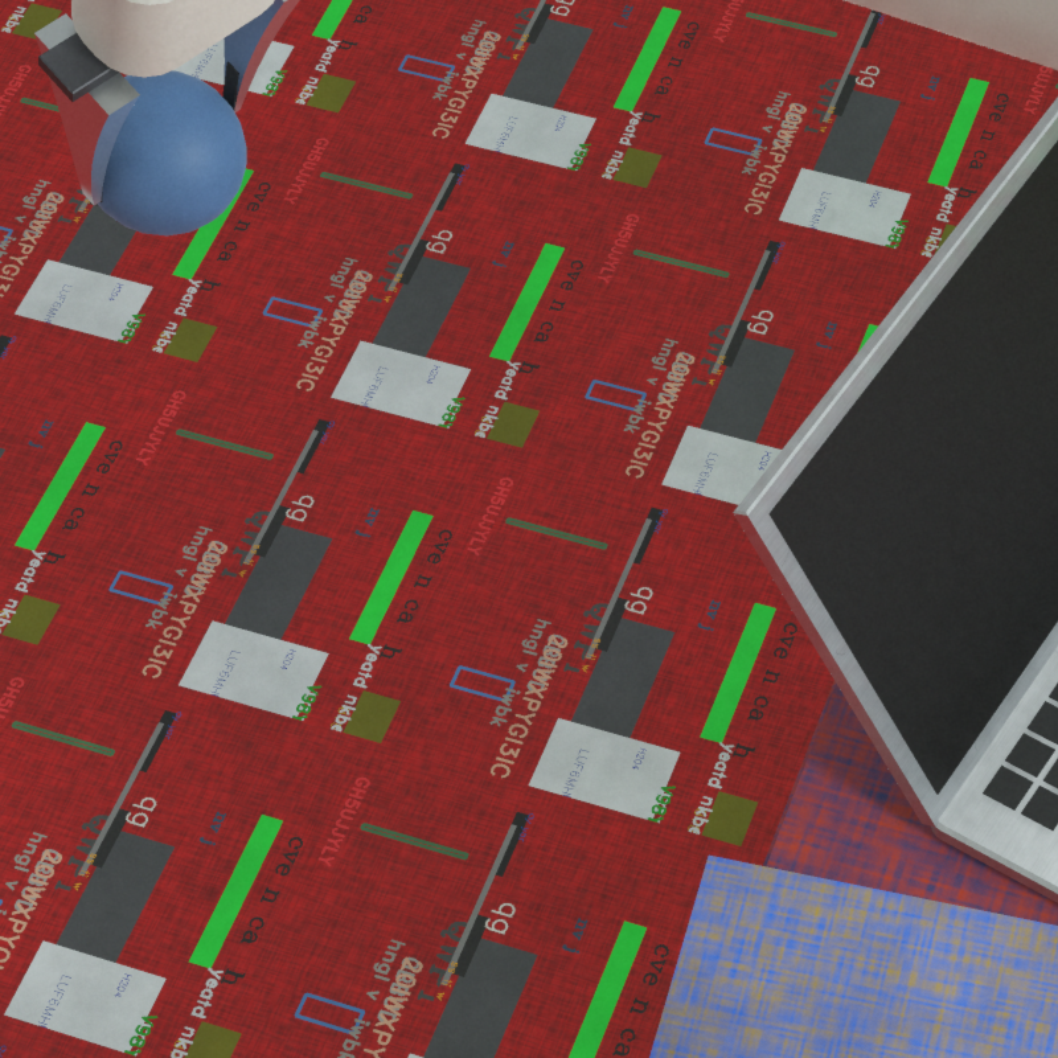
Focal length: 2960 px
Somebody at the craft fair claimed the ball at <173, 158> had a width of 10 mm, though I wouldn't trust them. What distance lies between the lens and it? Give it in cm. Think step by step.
True span ≈ 4.4 cm
Edges: (115, 142), (243, 169)
Span in pixels = √((243 − 115)² + (169 − 142)²) = 131 px
Distance = focal length × true span ÷ span in pixels = 2960 × 4.4 ÷ 131 = 99.4 cm
